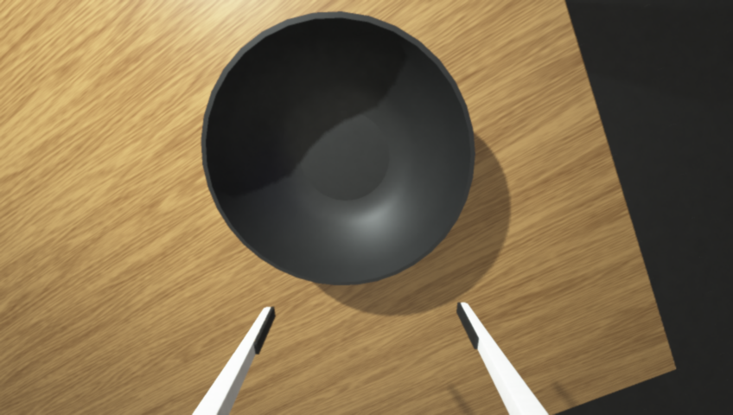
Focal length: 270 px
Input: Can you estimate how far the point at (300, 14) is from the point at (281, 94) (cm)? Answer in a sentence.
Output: In the real scene, the point at (281, 94) and the point at (300, 14) are separated by 6.1 centimeters, point to point.
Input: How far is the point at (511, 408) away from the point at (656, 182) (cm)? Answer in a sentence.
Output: In the real scene, the point at (511, 408) and the point at (656, 182) are separated by 142.2 centimeters, point to point.
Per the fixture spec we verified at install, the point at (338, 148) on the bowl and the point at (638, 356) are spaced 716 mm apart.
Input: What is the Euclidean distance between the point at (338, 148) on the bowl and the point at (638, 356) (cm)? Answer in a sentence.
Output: The 3D distance between the point at (338, 148) on the bowl and the point at (638, 356) comes to 71.6 centimeters.
